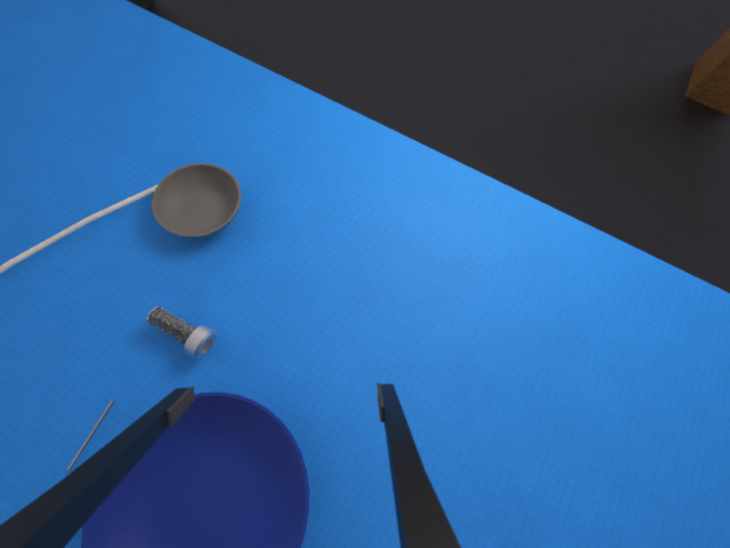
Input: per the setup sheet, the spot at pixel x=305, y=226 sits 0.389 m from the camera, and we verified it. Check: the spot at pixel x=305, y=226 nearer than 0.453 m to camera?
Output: Yes.
